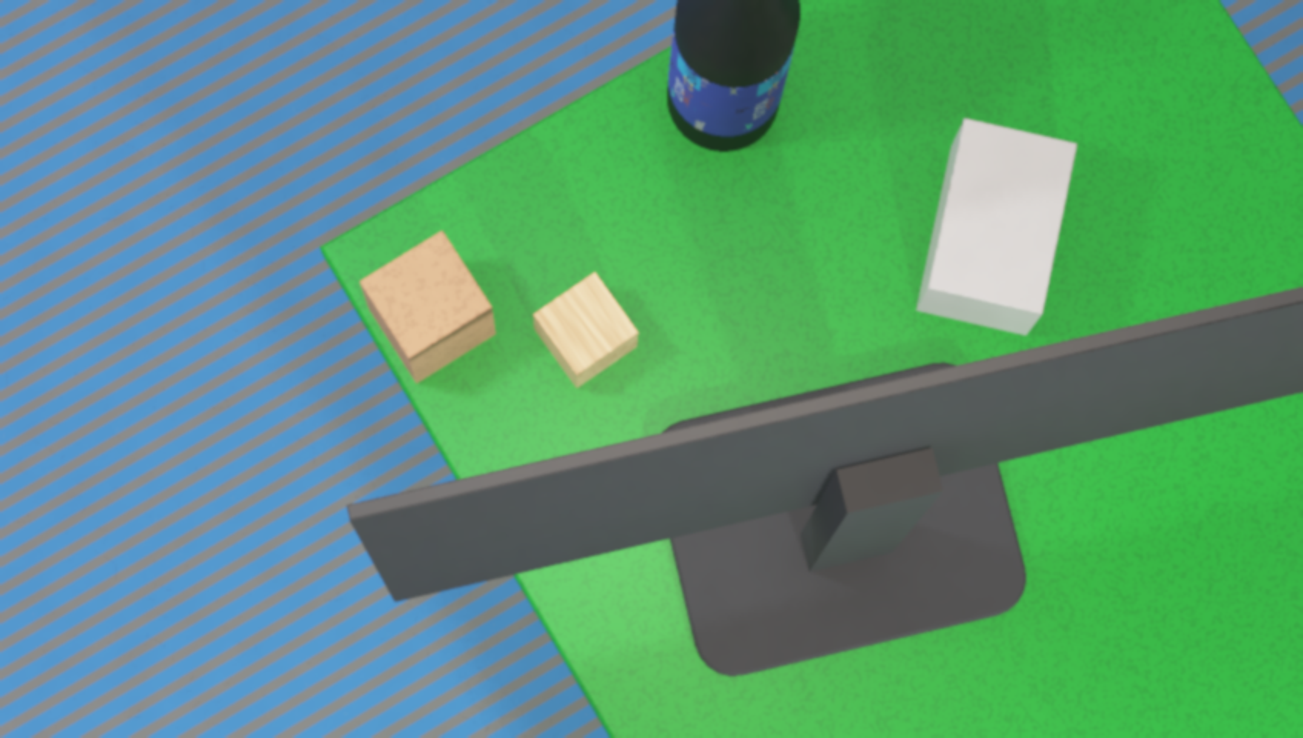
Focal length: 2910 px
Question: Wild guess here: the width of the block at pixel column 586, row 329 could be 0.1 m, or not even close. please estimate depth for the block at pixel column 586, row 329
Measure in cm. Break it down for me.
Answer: Actual size ≈ 5.2 cm
Endpoints: (551, 353), (618, 307)
Apparent size = √((618 − 551)² + (353 − 307)²) = 81 px
Distance from the camera = focal length × actual size ÷ apparent size = 2910 × 5.2 ÷ 81 = 186.8 cm
